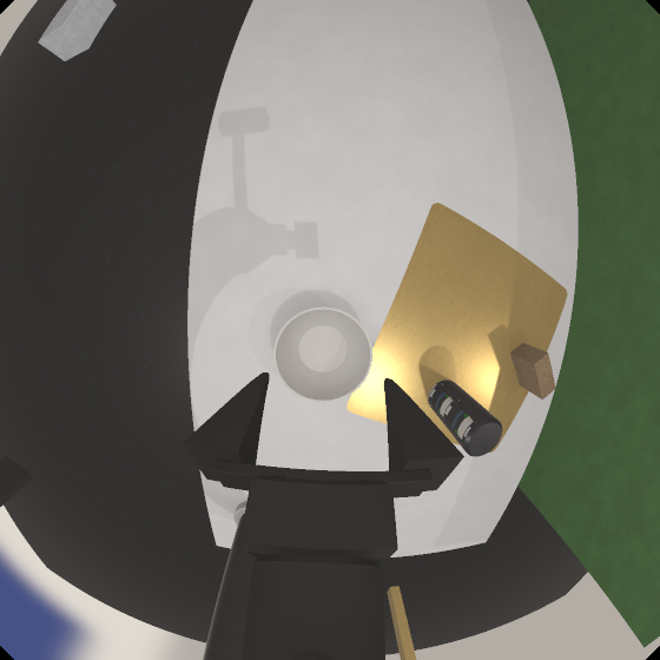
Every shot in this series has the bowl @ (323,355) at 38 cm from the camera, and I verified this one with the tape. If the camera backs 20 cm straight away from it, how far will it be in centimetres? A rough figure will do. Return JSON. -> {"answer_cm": 58}
